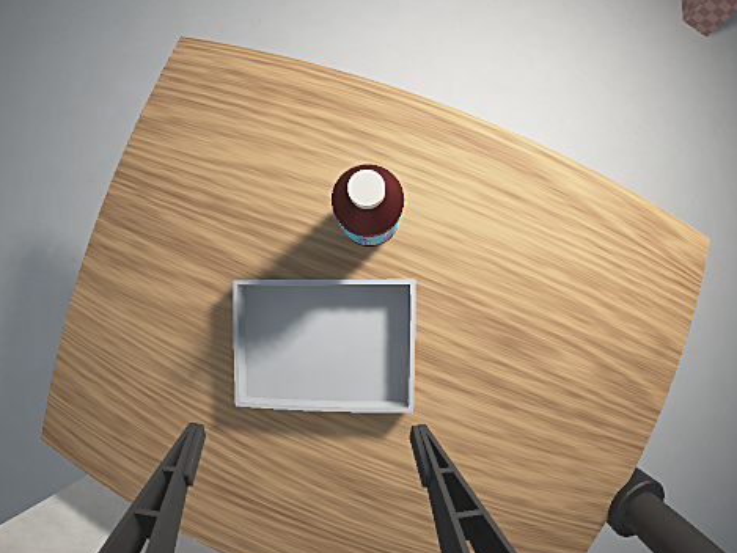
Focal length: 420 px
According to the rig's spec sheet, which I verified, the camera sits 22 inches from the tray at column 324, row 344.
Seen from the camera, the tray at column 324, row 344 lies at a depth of 22 inches.
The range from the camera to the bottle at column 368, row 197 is 15.6 inches.
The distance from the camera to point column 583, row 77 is 53.5 inches.
